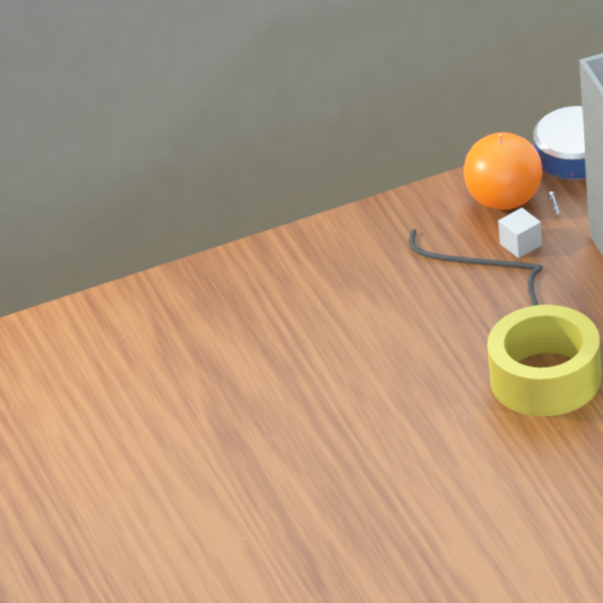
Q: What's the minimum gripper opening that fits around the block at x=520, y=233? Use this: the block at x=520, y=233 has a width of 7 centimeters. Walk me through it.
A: True span = 7.0 cm (given)
So the width is 7.0 cm.
